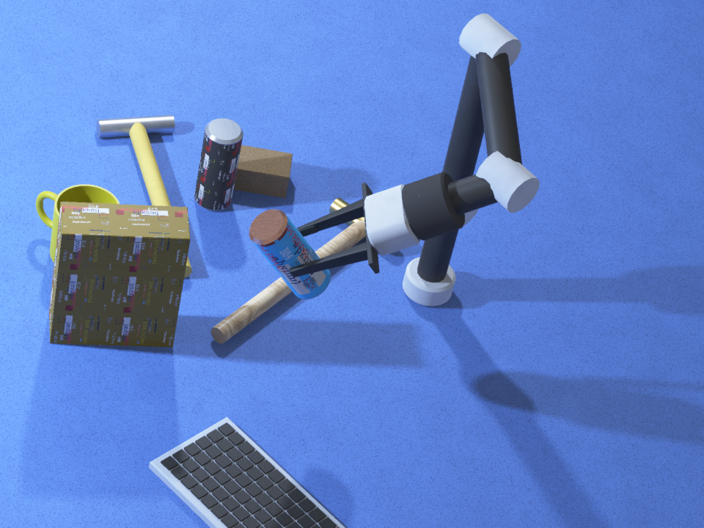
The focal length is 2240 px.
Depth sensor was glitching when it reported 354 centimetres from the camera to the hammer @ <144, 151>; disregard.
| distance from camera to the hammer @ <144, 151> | 318 centimetres |
